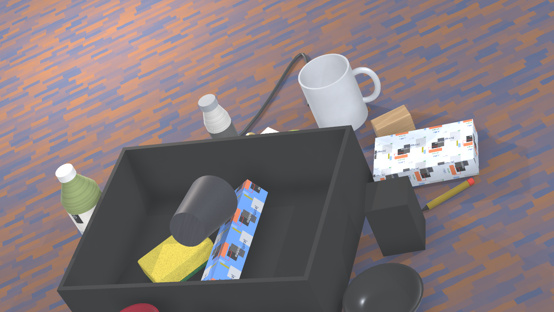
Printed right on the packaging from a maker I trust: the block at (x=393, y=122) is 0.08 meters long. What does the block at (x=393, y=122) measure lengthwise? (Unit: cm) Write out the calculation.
True size = 8.0 cm (as stated)
Answer: 8.0 cm
